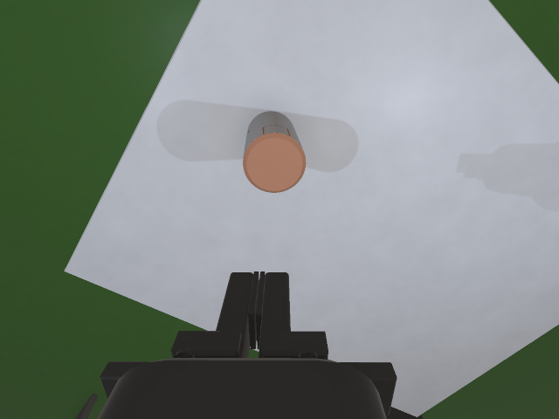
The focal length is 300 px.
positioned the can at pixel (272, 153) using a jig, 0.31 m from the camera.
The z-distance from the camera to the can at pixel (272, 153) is 0.31 m.
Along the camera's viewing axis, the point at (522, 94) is 0.42 m out.
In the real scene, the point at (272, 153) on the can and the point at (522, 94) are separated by 0.37 m, point to point.
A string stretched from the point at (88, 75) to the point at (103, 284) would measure 0.85 m.
